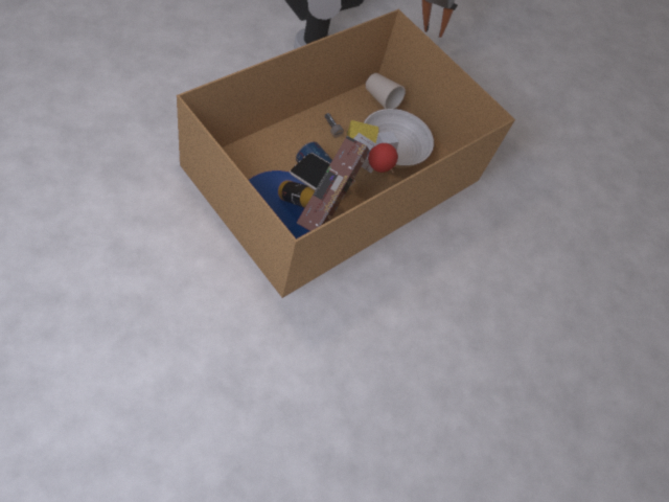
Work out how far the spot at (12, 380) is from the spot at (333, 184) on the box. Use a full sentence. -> As the crow flies, the spot at (333, 184) on the box to the spot at (12, 380) is 684 millimetres.
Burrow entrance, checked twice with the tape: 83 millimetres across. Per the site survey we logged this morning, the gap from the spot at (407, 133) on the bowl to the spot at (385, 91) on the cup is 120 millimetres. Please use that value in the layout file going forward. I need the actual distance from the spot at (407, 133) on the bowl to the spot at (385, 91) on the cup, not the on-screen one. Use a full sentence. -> The direct distance between the spot at (407, 133) on the bowl and the spot at (385, 91) on the cup works out to 120 millimetres.
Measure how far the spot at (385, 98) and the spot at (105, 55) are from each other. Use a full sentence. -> Measured point to point, the spot at (385, 98) and the spot at (105, 55) are 701 millimetres apart.
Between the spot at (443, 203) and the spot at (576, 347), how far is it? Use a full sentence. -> Taking depth into account, the spot at (576, 347) and the spot at (443, 203) are 440 millimetres apart.
